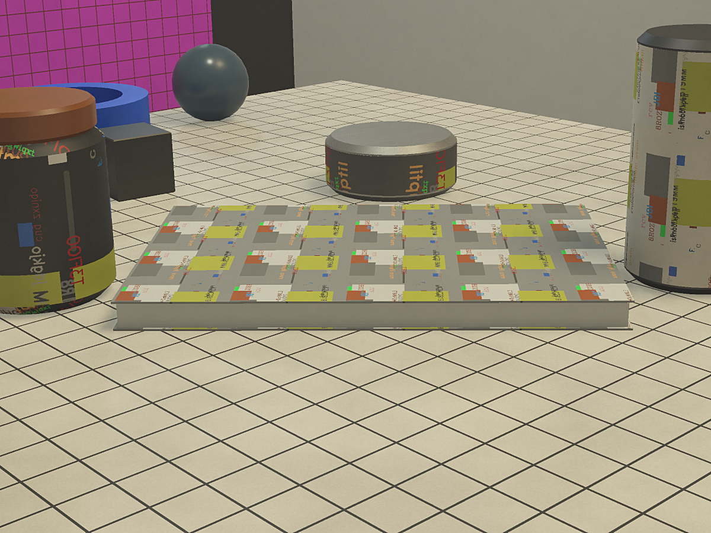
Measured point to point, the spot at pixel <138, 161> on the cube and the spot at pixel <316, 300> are 26 centimeters apart.
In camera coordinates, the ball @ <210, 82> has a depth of 95.4 centimeters.
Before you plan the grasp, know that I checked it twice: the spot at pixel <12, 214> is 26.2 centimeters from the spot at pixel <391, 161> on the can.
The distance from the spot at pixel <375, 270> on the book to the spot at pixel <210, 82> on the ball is 42 centimeters.
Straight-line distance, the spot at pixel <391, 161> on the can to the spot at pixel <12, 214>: 26.2 centimeters.
